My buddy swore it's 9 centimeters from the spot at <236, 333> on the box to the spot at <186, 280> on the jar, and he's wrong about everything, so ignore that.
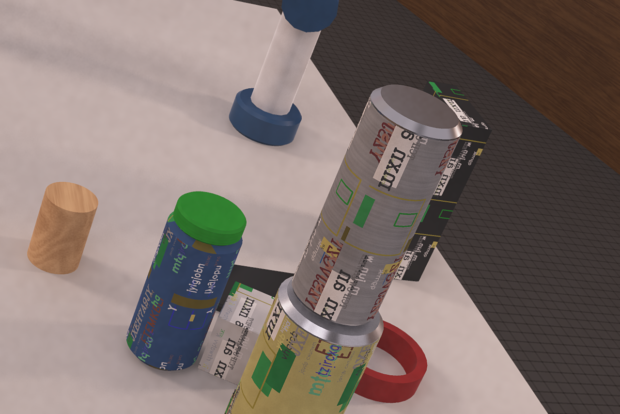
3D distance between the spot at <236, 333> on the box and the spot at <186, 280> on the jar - 8 centimeters
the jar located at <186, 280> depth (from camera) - 100 centimeters
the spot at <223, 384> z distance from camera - 106 centimeters
